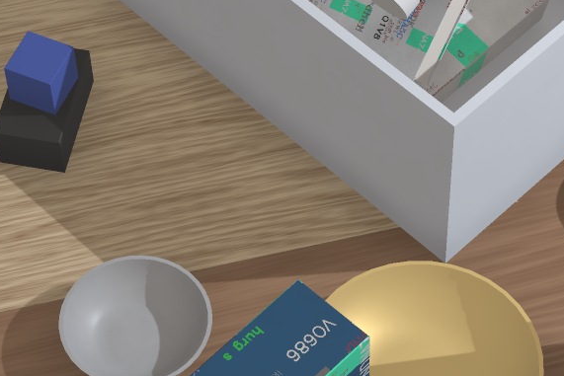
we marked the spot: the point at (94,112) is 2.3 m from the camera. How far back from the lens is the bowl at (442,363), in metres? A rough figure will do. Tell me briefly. The distance from the camera to the bowl at (442,363) is 2.1 m.
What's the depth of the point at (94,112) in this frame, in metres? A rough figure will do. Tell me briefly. The z-distance from the camera to the point at (94,112) is 2.3 m.
